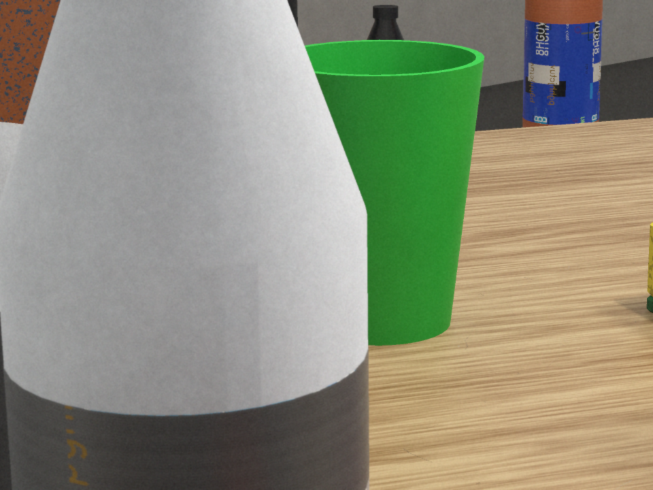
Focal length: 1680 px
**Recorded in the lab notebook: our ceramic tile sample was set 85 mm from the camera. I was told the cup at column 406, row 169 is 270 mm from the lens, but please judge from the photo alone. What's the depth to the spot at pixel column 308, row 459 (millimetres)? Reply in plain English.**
The spot at pixel column 308, row 459 has a depth from the camera of 262 mm.

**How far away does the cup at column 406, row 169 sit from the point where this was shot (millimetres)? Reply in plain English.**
The cup at column 406, row 169 has a depth from the camera of 598 mm.

